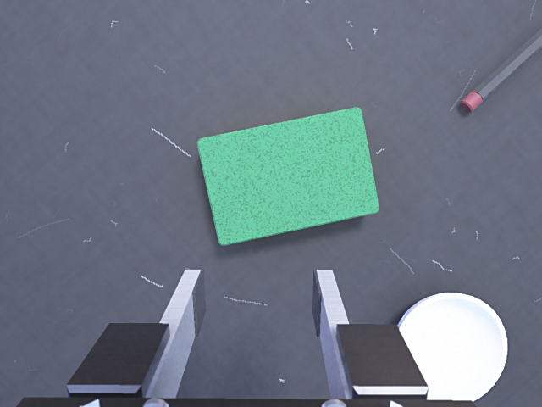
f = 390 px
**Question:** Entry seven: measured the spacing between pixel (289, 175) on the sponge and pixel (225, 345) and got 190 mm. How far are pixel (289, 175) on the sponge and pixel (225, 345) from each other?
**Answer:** 190 mm

